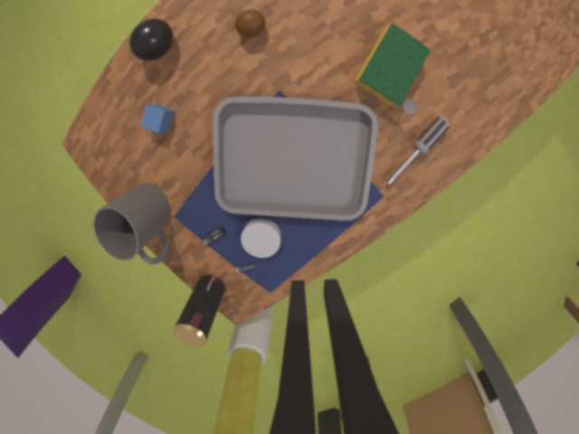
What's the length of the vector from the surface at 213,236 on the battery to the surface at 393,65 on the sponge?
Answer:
Roughly 35.9 centimetres.
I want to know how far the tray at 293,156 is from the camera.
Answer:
Roughly 35 centimetres.
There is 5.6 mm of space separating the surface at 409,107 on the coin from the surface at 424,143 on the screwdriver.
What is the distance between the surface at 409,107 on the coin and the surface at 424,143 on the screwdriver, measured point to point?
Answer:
I think there's been a mix-up: it looks like 5.6 centimetres, not 5.6 mm.
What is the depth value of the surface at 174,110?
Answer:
Roughly 32.6 centimetres.
